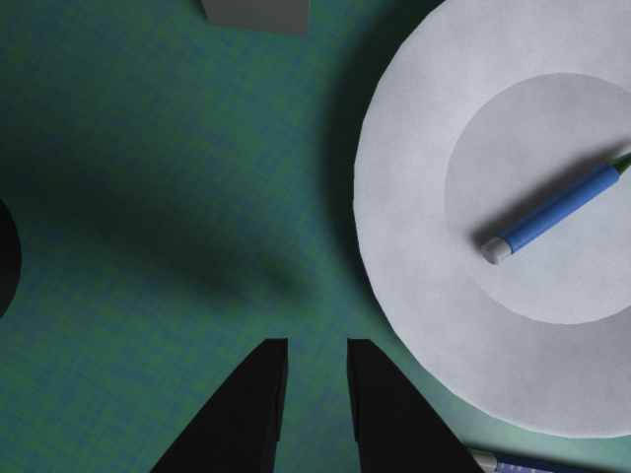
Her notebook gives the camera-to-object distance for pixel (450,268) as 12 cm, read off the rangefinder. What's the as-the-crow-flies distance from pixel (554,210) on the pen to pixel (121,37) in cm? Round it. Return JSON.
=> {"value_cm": 15}
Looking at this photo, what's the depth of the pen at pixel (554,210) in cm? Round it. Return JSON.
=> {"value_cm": 12}
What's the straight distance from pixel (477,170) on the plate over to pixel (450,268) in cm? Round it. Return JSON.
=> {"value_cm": 3}
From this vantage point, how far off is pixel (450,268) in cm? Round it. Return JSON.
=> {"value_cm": 12}
